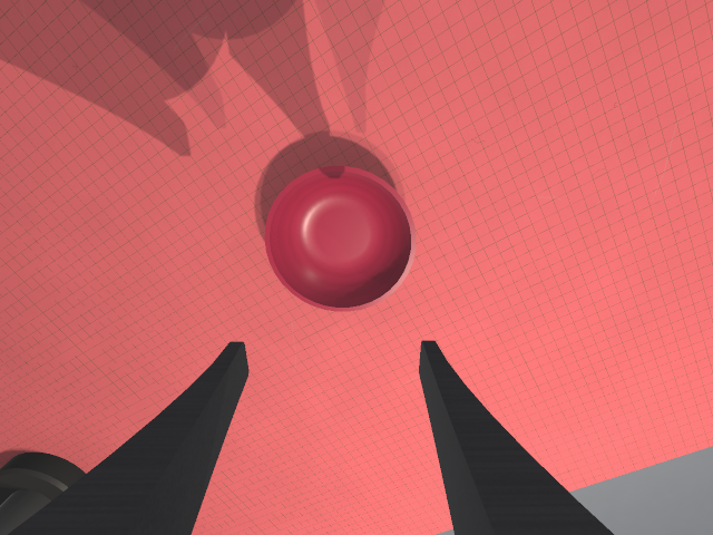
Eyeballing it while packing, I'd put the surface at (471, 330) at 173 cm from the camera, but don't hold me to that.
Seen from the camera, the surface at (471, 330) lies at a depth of 26 cm.
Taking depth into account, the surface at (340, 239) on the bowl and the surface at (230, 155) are 9 cm apart.
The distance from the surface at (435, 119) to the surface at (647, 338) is 22 cm.
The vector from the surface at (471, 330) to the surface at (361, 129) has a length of 16 cm.
